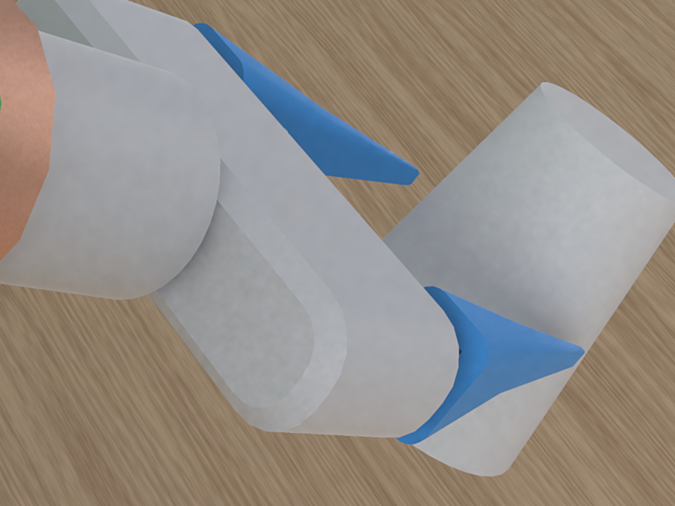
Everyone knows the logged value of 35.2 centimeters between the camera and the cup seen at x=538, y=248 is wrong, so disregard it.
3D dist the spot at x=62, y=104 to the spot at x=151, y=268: 4.9 centimeters
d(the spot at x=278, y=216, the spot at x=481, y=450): 16.4 centimeters
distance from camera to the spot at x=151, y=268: 36.4 centimeters
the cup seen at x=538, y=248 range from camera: 48.6 centimeters
